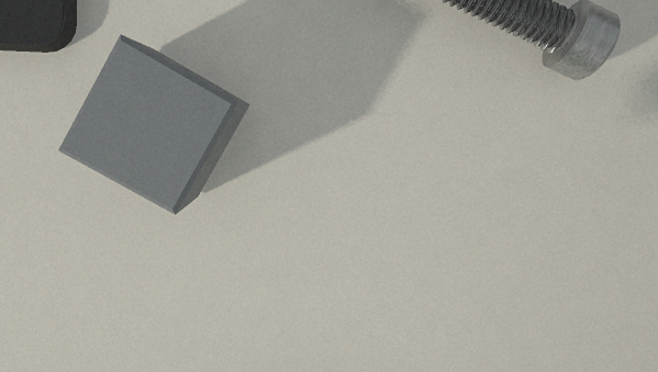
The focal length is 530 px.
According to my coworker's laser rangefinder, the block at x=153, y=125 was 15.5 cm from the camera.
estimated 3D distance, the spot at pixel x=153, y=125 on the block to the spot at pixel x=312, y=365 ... 11.2 cm
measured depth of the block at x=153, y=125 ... 15.5 cm
